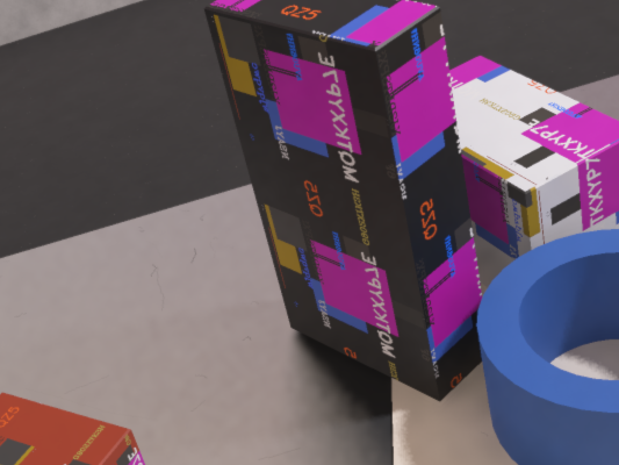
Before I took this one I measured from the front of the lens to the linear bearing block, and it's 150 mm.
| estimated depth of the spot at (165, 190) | 2232 mm |
